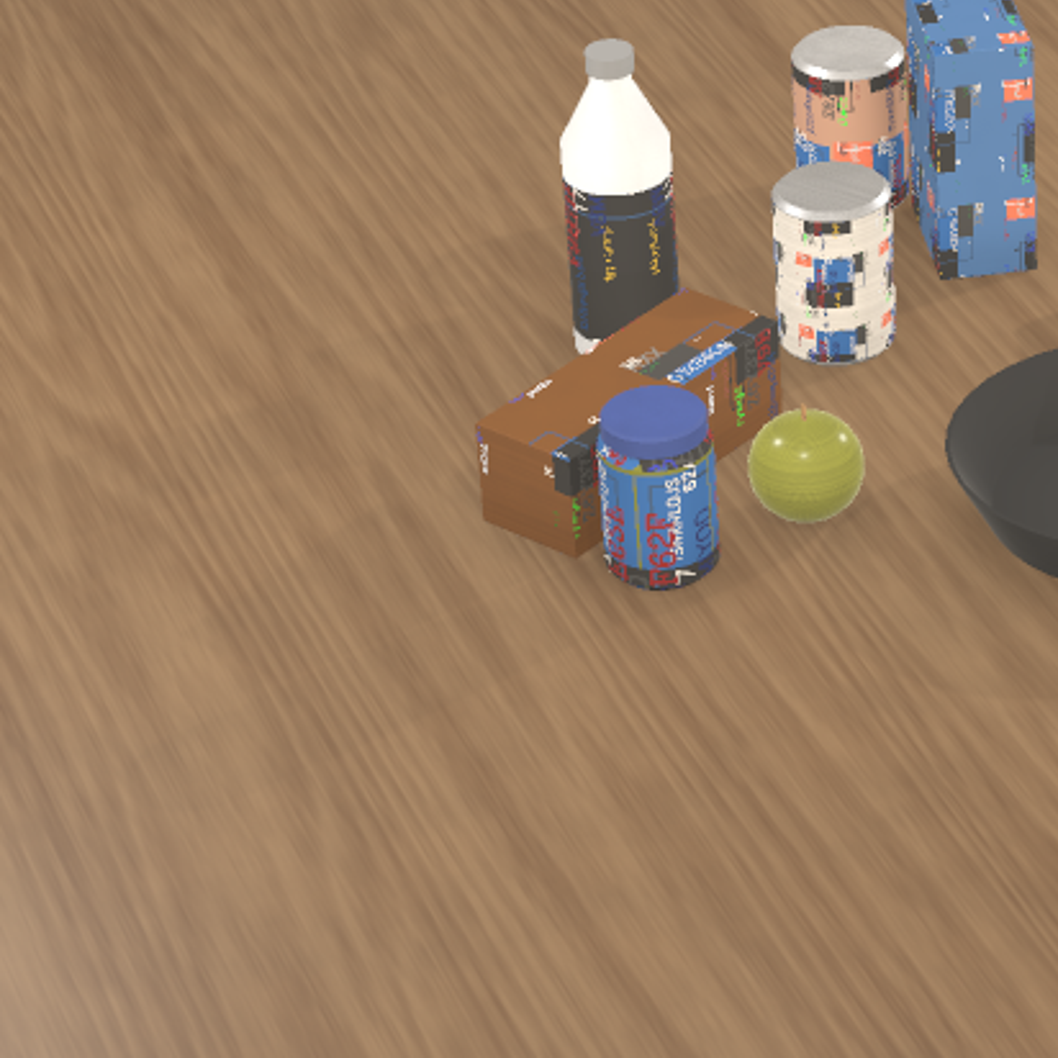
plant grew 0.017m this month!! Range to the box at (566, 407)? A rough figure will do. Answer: ~2.9m
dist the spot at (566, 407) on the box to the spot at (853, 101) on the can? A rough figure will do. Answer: ~0.4m
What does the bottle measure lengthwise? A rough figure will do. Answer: ~0.2m
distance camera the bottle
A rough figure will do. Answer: ~3m
